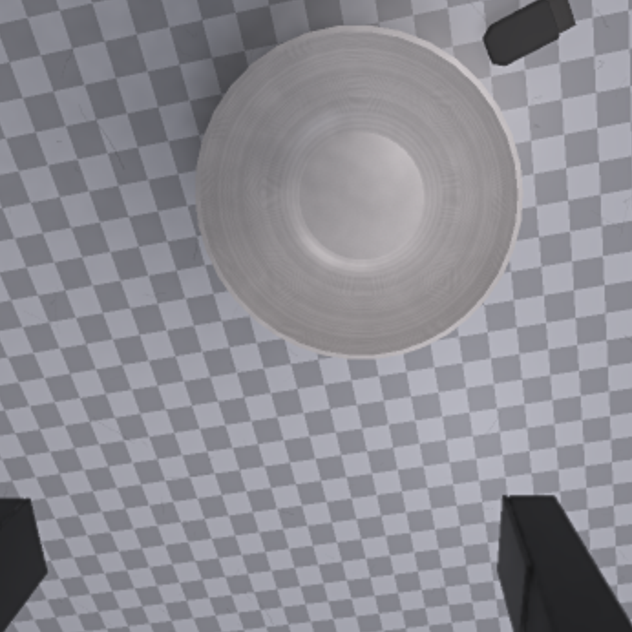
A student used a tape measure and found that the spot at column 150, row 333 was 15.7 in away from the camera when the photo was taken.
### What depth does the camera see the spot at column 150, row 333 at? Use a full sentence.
The camera sees the spot at column 150, row 333 at a depth of 15.7 in.

